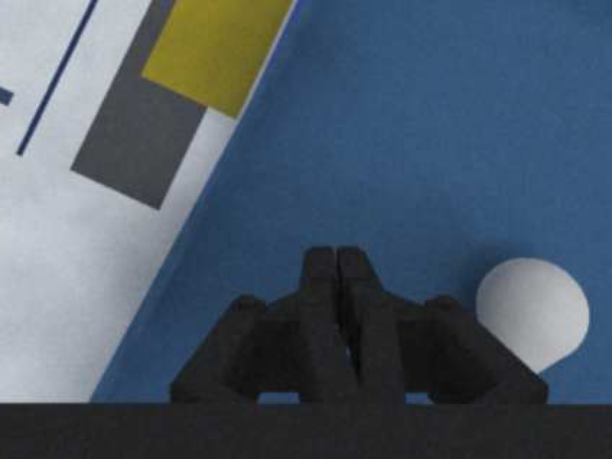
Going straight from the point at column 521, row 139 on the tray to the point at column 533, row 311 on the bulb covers 69 mm.
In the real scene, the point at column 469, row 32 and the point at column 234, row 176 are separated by 109 mm, point to point.
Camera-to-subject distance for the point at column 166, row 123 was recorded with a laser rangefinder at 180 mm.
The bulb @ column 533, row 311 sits 154 mm from the camera.
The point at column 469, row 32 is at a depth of 179 mm.
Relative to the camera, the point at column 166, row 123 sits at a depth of 180 mm.
